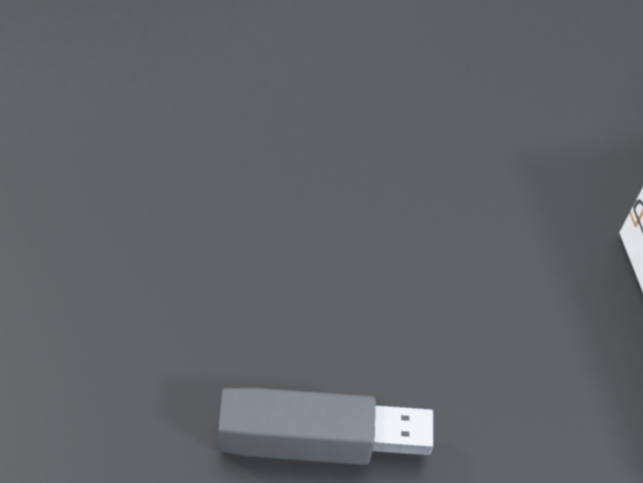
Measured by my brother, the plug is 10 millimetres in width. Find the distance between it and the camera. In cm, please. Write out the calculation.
Actual size ≈ 1.0 cm (from the question)
Edges: (324, 460), (328, 393)
Size in the image = √((328 - 324)² + (460 - 393)²) = 67 px
Focal length ≈ 1140 px
Depth = focal length × actual size / size in the image = 1140 × 1.0 / 67 = 17.0 cm
